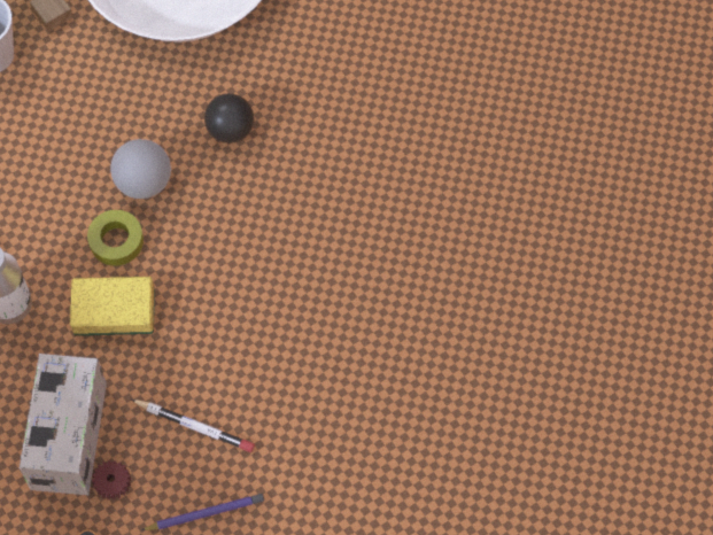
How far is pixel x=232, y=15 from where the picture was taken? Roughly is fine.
Looks like 2.4 meters.
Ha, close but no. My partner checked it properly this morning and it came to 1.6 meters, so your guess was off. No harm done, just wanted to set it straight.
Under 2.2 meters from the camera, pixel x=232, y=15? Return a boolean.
True
